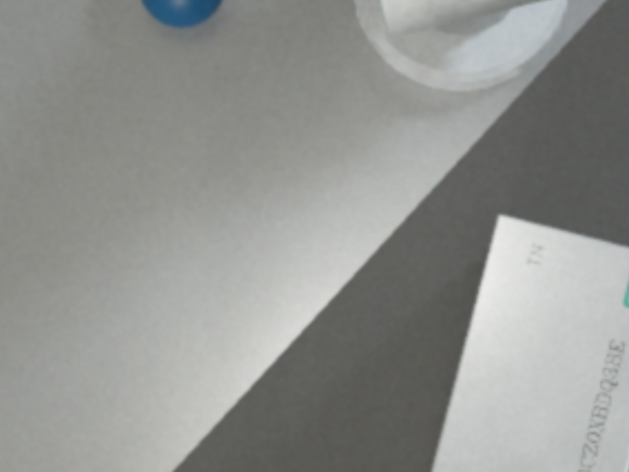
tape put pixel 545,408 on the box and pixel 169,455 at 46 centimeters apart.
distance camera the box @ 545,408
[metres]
roughly 1.32m

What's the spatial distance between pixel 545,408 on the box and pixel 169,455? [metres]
0.46m

